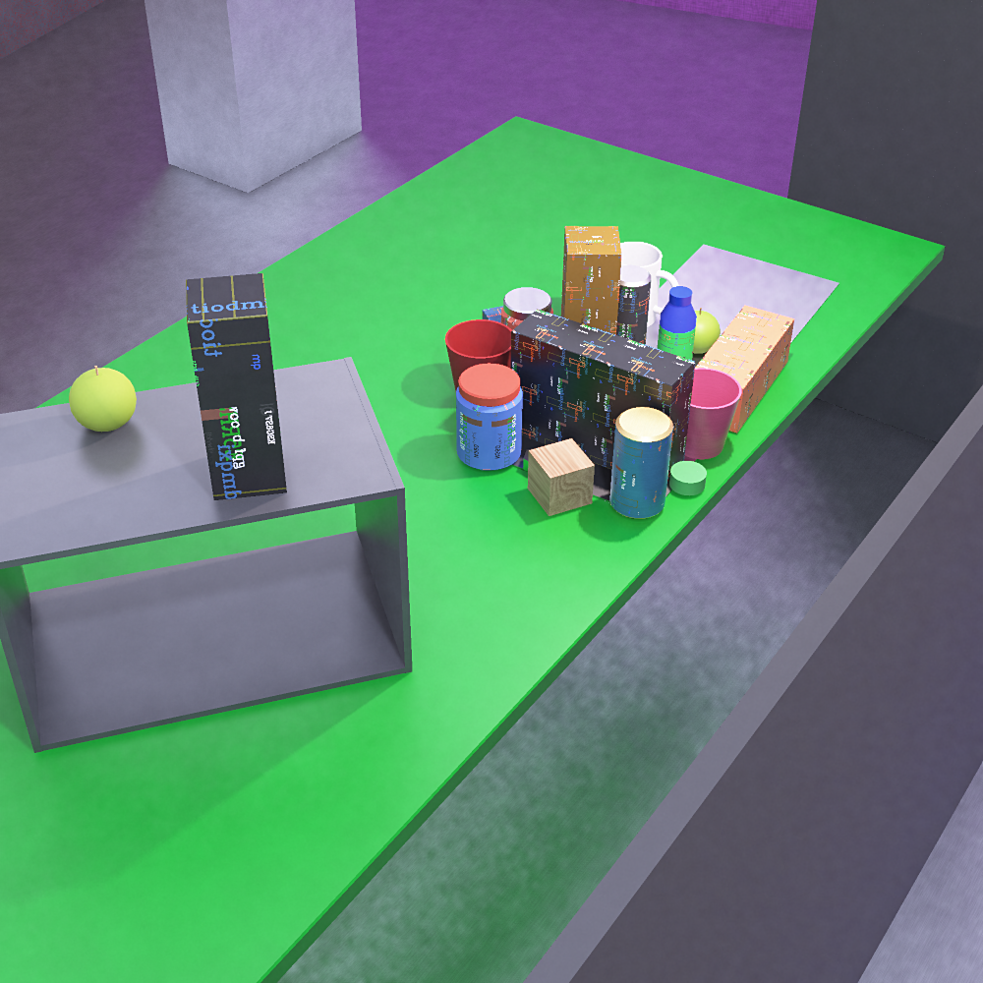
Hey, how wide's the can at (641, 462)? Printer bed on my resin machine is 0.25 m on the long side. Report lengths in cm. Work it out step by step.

Distance ≈ 164.5 cm
Edge pixels: (612, 460), (668, 465)
Size in the image = √((668 − 612)² + (465 − 460)²) = 56 px
Focal length ≈ 1420 px
Real size = distance × size in the image ÷ focal length = 164.5 × 56 ÷ 1420 = 6.5 cm
